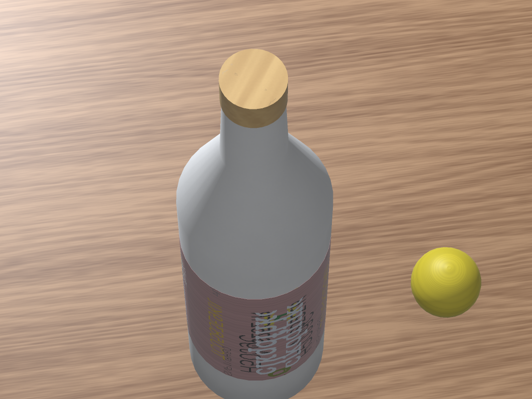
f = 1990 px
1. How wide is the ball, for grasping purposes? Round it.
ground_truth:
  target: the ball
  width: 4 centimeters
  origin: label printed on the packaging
4 centimeters
